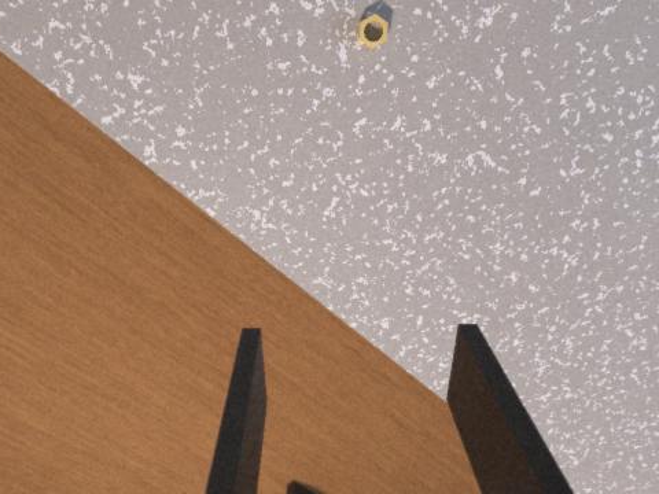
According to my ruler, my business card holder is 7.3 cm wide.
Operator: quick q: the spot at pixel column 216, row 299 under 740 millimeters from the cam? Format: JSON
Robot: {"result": false}
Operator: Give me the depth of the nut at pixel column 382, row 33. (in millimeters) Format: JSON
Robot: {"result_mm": 208}
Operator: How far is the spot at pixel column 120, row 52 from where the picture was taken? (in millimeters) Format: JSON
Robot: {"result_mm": 210}
